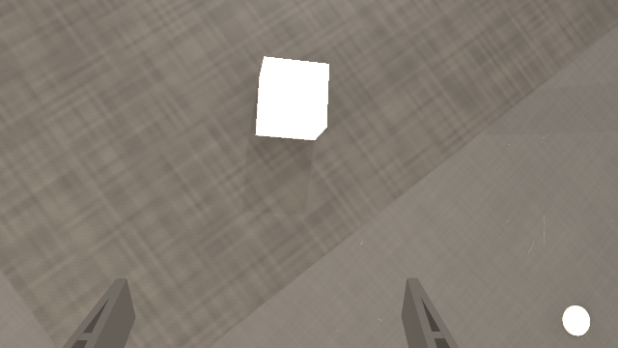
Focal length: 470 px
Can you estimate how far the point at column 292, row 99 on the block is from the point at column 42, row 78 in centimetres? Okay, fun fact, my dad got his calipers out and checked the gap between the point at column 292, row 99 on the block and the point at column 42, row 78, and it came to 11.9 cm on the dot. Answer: 11.9 cm
